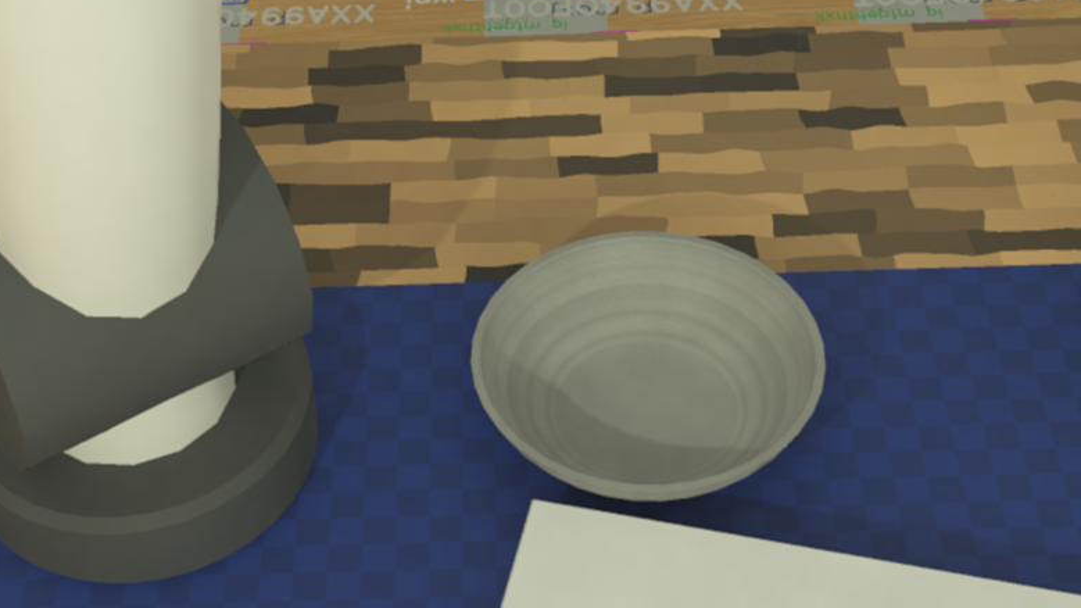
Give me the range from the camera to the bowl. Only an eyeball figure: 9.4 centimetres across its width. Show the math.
Physical size ~ 12.4 cm
Endpoints: (472, 366), (824, 366)
Size in the image = 824 - 472 = 352 px
Focal length ~ 2160 px
Depth = focal length * physical size / size in the image = 2160 * 12.4 / 352 = 76.1 cm
